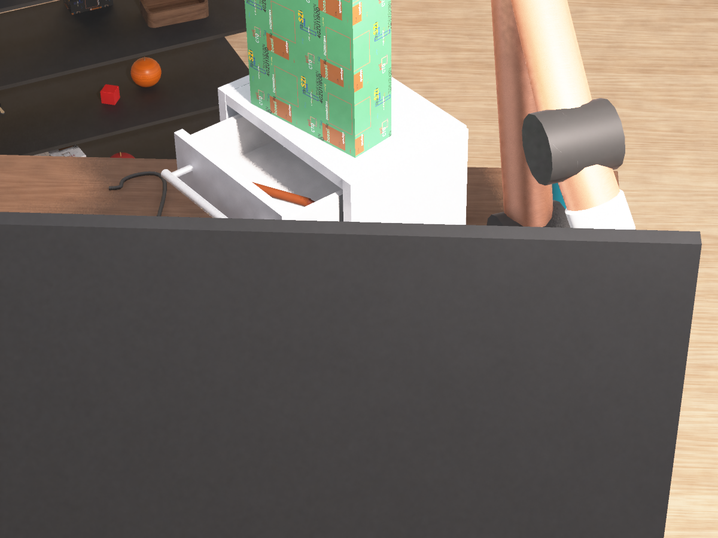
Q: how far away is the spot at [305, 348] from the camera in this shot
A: 1.82 m
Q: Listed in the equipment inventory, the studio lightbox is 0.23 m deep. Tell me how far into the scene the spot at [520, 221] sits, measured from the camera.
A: 2.26 m
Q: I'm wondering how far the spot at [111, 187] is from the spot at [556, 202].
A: 0.66 m
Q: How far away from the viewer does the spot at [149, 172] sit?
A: 2.6 m
